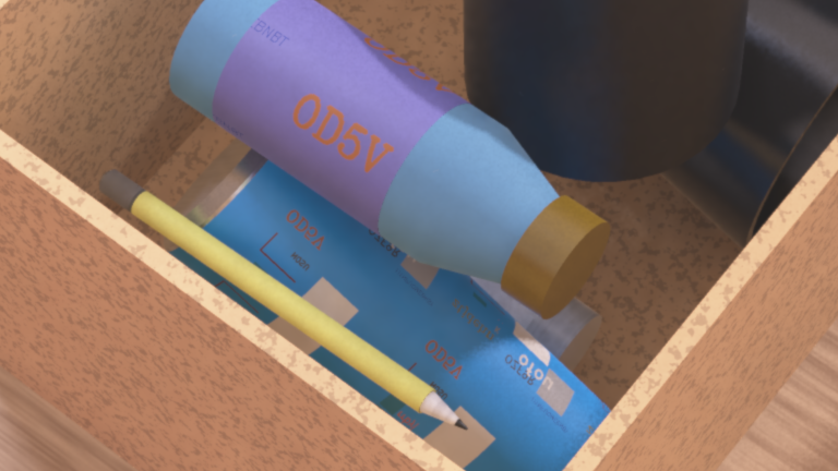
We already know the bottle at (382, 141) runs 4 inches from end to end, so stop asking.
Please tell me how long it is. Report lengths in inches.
The overall length of the bottle at (382, 141) works out to 4 inches.

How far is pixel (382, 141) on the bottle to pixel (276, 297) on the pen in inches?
Pixel (382, 141) on the bottle and pixel (276, 297) on the pen are 2 inches apart.

